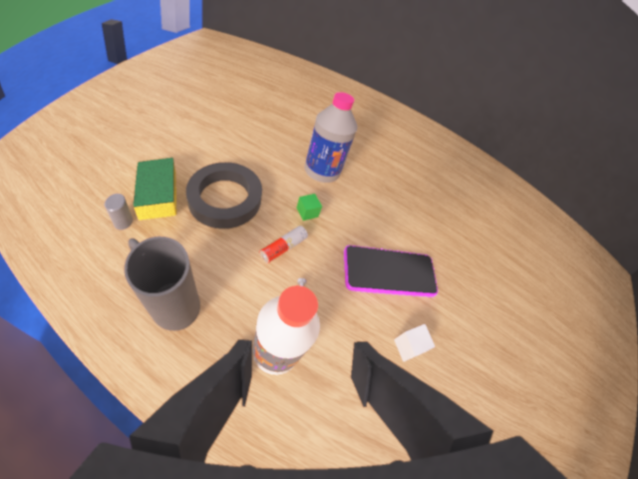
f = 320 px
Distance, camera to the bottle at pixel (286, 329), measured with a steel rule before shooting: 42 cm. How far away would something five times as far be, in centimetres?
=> 210
